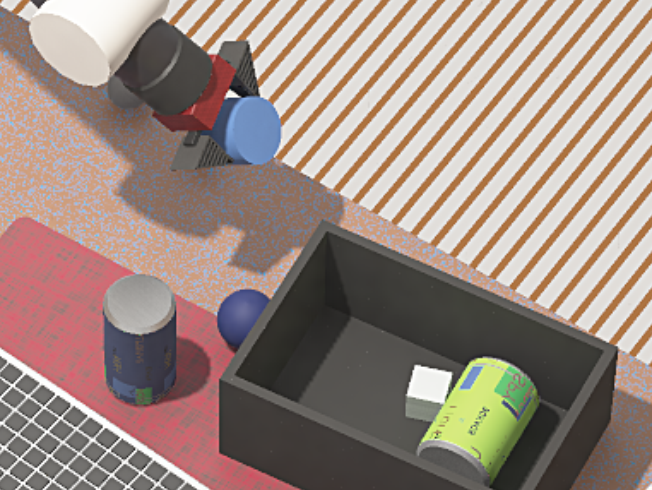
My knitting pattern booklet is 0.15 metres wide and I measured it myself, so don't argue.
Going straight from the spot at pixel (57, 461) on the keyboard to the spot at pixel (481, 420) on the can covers 0.39 metres.
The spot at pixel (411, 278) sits 4.89 metres from the camera.
